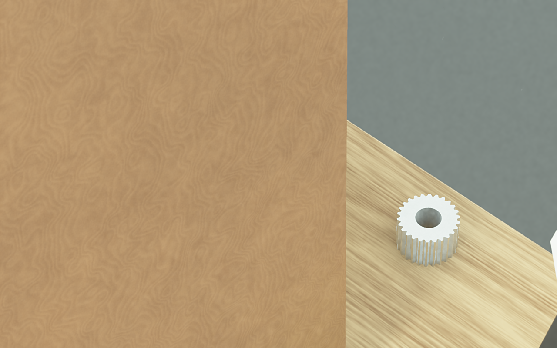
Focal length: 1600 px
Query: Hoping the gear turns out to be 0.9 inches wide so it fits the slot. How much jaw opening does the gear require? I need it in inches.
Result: 1.3 inches
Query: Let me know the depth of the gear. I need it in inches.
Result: 33.4 inches
